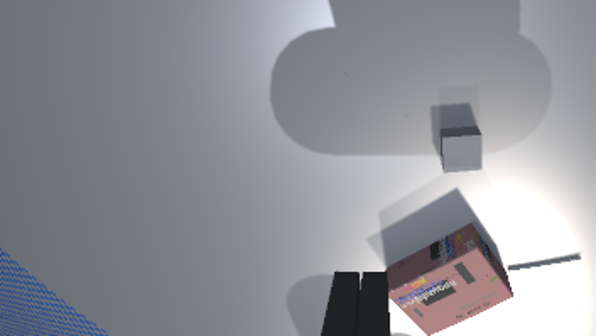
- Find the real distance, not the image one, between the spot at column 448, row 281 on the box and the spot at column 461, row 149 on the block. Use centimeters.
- Around 8.9 centimetres.
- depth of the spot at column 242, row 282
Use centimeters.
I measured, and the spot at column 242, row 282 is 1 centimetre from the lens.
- That 1 centimetre doesn't fit this picture. I'd estimate 32.5 centimetres.
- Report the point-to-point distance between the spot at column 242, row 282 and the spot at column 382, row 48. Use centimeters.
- Roughly 21 centimetres.
